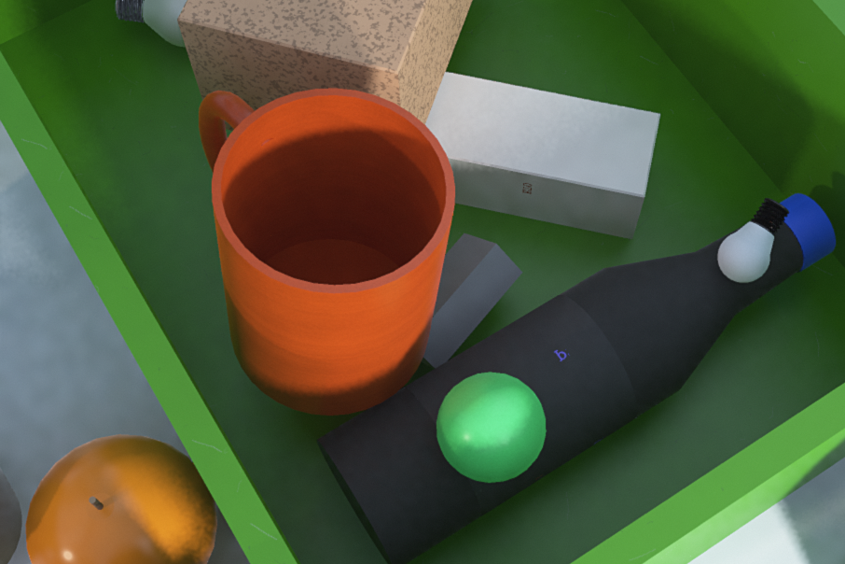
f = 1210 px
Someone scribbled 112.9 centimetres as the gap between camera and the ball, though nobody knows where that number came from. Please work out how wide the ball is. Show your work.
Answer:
Depth ≈ 43.2 cm
Edges: (436, 427), (545, 427)
Size in the image = 545 − 436 = 109 px
Physical size = depth × size in the image ÷ focal length = 43.2 × 109 ÷ 1210 = 3.9 cm
